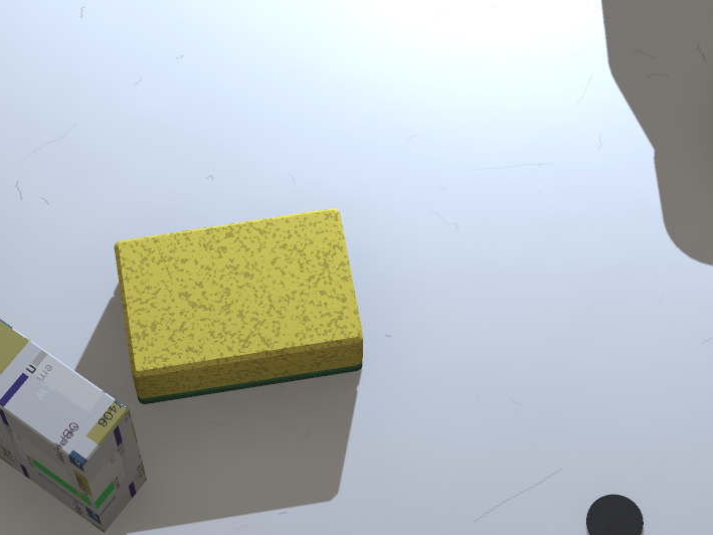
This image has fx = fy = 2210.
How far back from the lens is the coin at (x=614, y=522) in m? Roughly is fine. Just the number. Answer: 0.95
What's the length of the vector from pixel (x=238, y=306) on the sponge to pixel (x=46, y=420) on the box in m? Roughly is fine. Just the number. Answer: 0.12
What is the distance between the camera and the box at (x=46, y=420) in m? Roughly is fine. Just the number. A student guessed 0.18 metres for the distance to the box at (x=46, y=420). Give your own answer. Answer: 0.88
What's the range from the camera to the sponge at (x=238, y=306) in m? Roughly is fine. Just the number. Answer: 0.96
